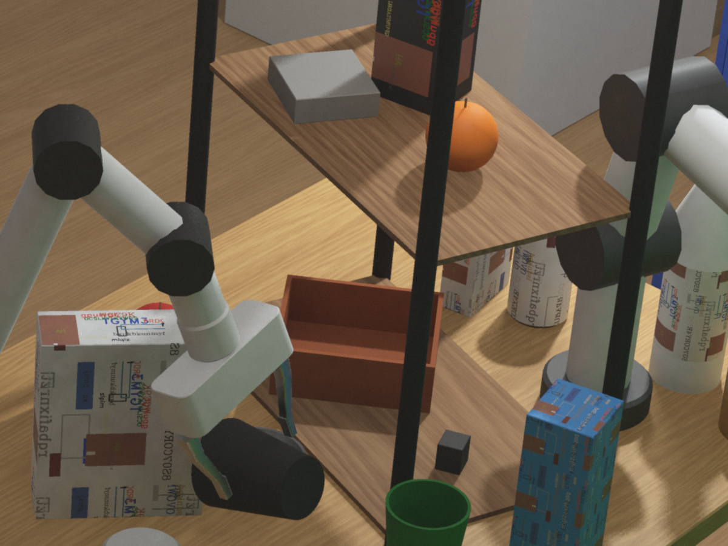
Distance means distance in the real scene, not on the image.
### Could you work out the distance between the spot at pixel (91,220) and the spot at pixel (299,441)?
5.1 feet

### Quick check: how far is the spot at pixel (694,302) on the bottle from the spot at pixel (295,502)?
1.9 feet

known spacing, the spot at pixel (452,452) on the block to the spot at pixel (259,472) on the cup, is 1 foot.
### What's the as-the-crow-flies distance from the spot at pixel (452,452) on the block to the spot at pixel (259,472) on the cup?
1 foot

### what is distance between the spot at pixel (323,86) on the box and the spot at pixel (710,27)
7.4 feet

